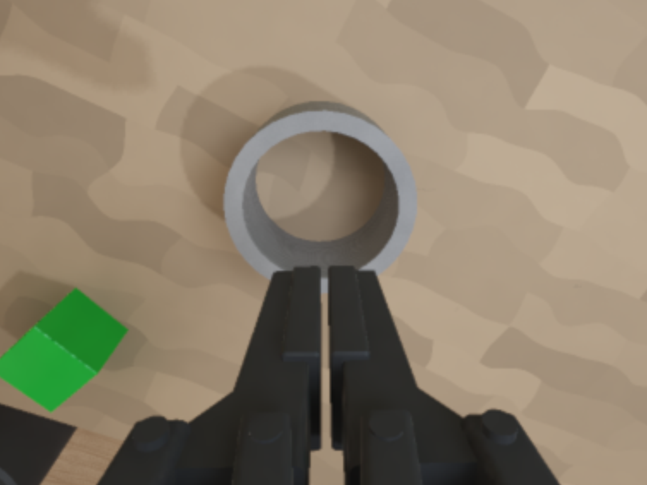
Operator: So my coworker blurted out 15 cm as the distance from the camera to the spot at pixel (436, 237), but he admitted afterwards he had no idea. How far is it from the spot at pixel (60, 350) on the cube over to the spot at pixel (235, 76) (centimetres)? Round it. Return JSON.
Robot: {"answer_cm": 18}
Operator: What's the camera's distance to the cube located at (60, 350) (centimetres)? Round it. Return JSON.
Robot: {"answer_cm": 24}
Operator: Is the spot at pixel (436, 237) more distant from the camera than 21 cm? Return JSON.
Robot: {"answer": true}
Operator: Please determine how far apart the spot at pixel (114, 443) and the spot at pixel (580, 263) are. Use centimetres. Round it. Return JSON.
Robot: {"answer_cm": 133}
